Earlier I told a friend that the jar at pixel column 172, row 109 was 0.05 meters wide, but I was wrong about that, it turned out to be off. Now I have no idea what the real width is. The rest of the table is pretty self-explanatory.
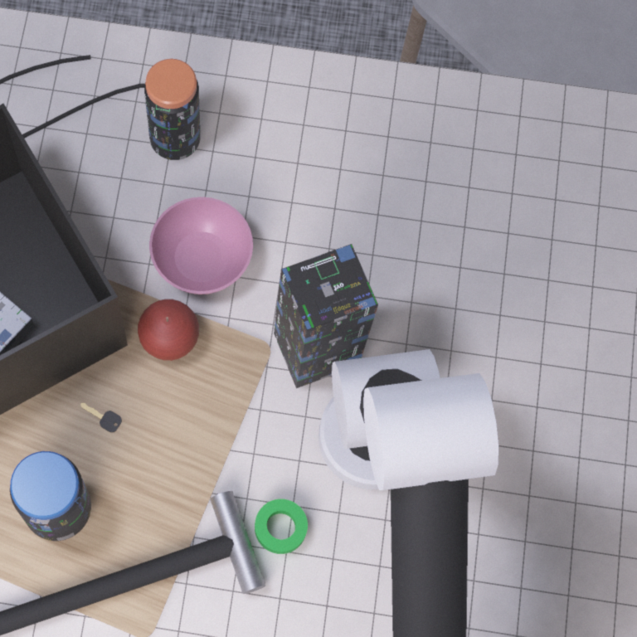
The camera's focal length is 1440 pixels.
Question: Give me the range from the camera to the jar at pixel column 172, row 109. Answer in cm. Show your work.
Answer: True size ≈ 6.0 cm
Edges: (146, 110), (199, 108)
Apparent size = √((199 - 146)² + (110 - 108)²) = 53 px
Depth = focal length · true size / apparent size = 1440 · 6.0 / 53 = 163.0 cm
